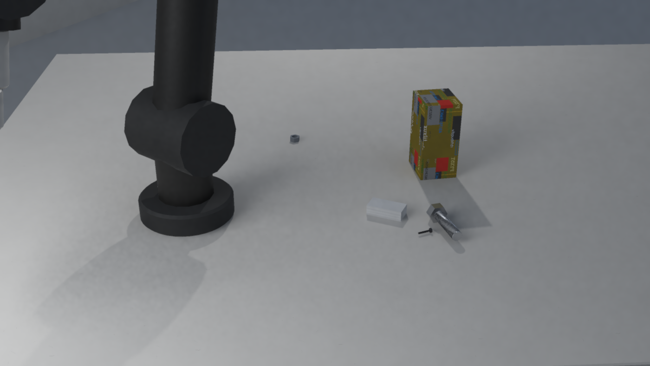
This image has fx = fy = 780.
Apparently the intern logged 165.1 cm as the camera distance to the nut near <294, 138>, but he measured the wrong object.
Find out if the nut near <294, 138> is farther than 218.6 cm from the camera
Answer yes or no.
No
